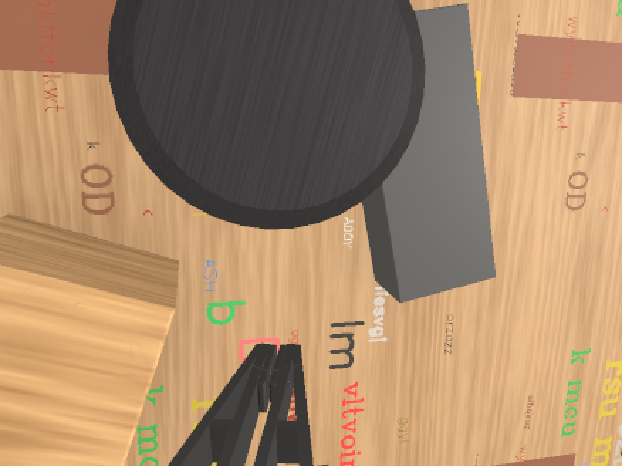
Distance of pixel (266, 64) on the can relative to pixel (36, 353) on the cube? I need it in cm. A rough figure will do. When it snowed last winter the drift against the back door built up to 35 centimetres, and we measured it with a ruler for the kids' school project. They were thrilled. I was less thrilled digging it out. 12
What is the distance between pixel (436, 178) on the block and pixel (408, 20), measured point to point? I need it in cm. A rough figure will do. 12
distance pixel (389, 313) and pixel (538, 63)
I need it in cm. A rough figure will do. 13
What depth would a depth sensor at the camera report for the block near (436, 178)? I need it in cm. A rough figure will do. 21
